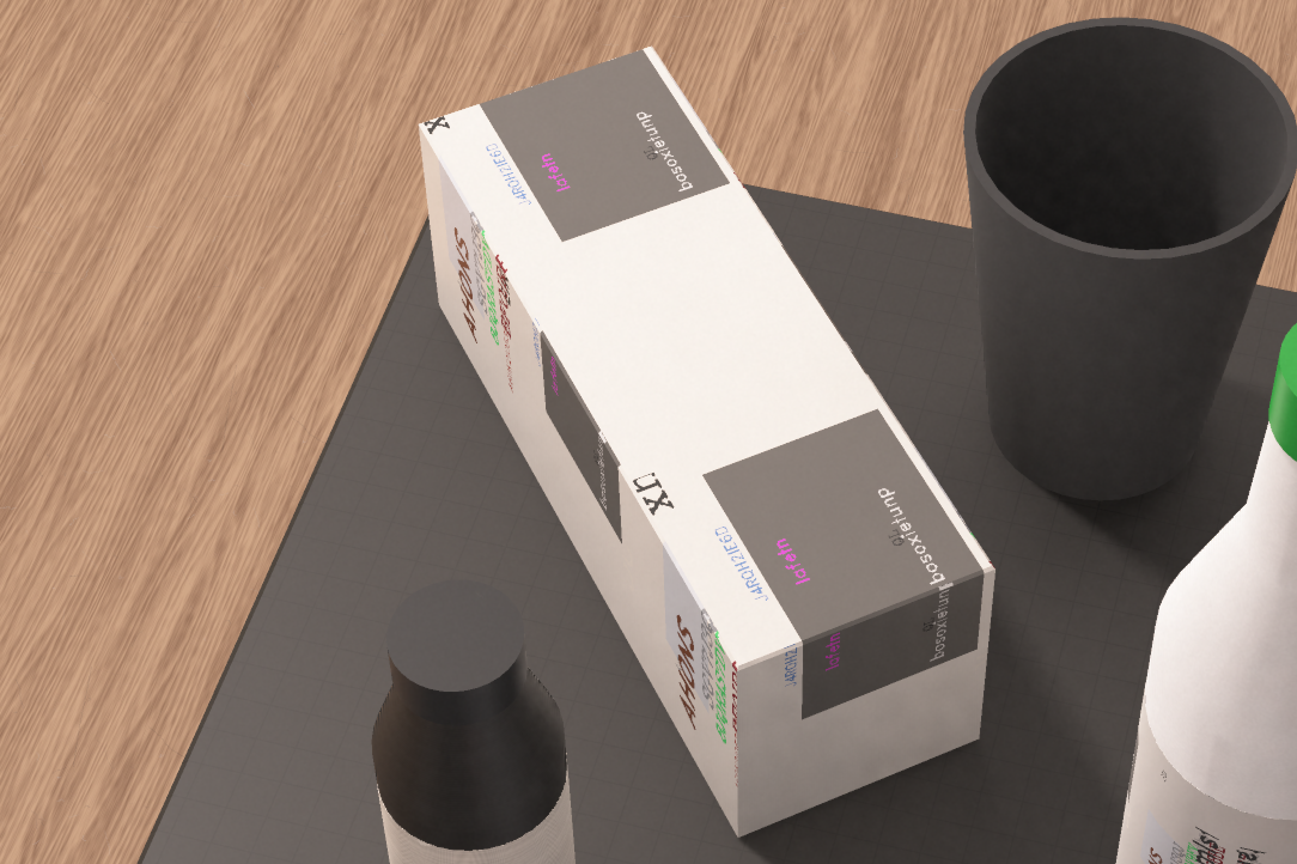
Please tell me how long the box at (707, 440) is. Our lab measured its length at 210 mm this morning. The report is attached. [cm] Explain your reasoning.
Real size ≈ 21.0 cm, as given
No estimate is needed, so the answer is 21.0 cm.
